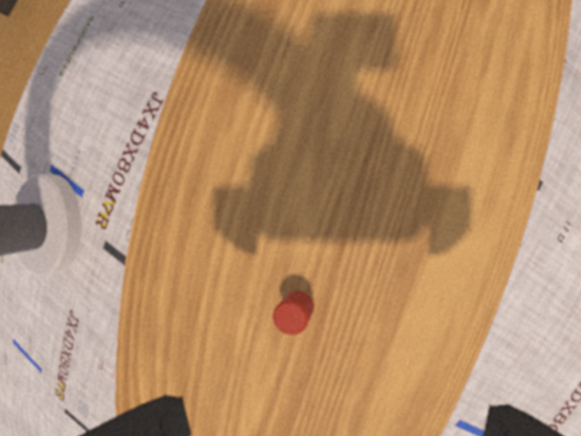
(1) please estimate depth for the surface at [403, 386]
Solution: 23 cm.
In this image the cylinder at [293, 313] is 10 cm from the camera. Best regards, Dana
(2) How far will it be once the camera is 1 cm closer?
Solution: 9 cm.
